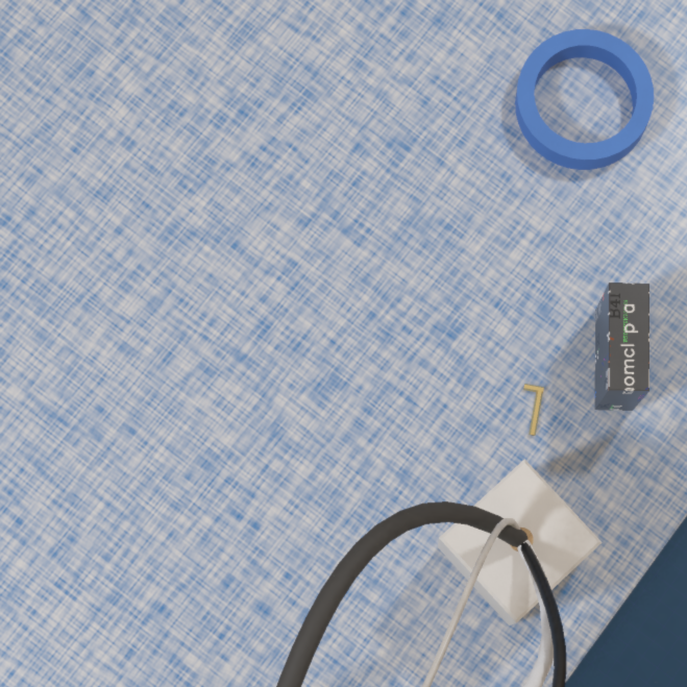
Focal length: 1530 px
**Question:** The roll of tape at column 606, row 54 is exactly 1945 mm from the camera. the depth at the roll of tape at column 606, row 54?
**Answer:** 1945 mm

